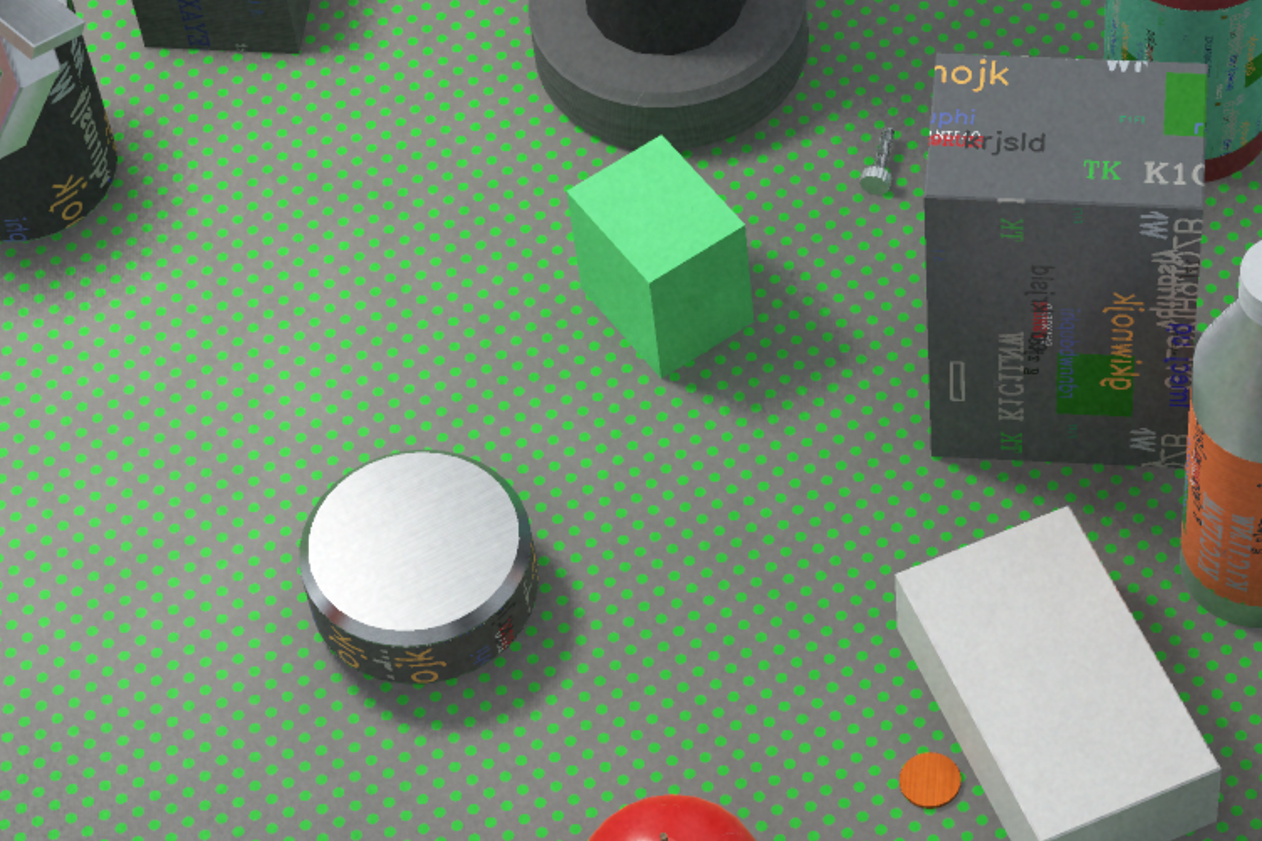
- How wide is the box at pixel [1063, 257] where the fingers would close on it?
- The box at pixel [1063, 257]: about 0.1 m.
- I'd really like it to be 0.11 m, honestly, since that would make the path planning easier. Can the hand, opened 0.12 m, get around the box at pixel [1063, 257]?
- Yes
